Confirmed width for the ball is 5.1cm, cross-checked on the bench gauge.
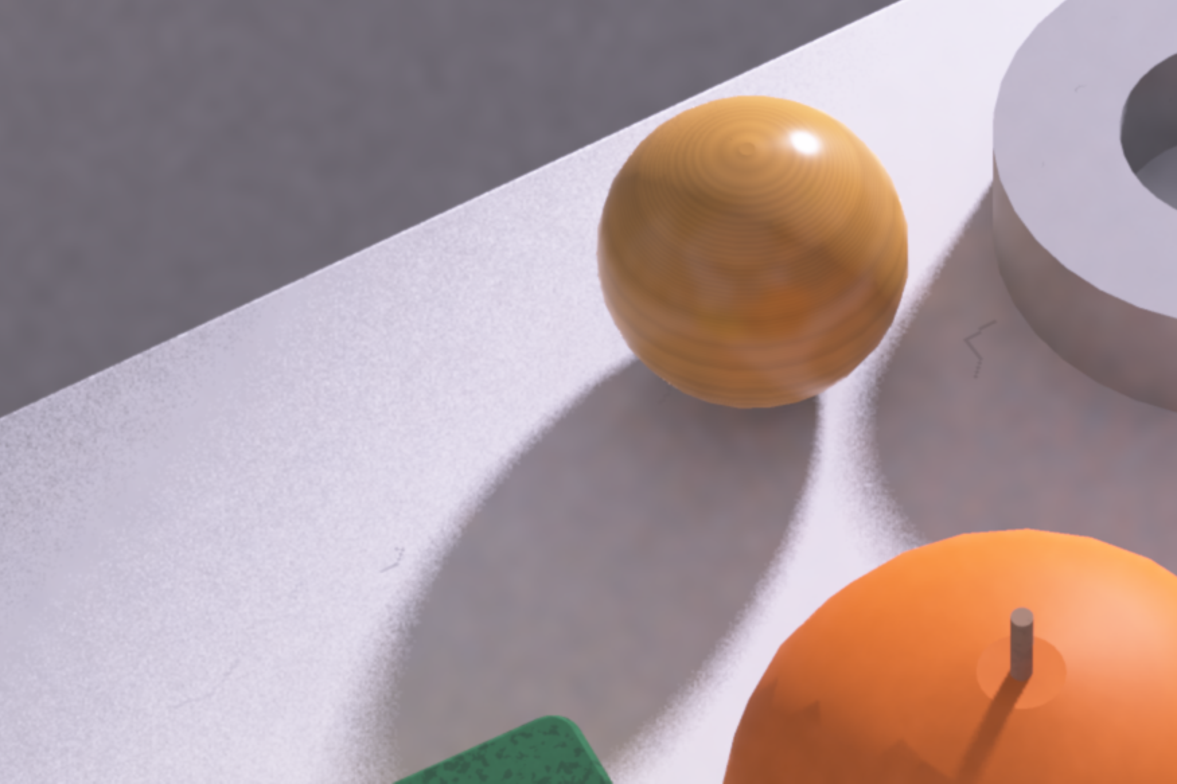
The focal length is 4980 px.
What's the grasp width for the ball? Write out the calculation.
Actual size ≈ 5.1 cm (your figure)
Answer: 5.1 cm
